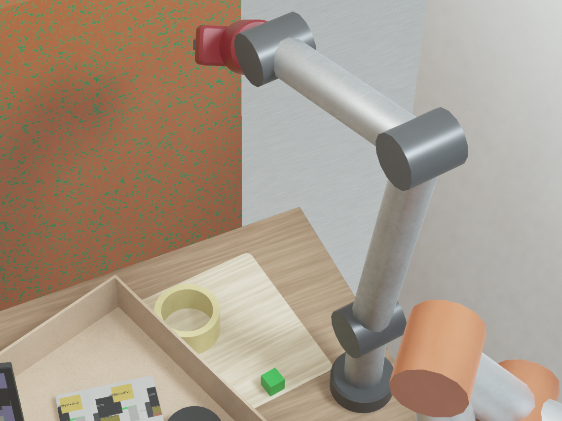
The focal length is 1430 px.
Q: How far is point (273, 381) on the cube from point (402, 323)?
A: 0.23 m
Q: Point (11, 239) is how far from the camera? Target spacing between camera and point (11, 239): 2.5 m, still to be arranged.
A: 2.43 m
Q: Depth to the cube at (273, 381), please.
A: 2.04 m
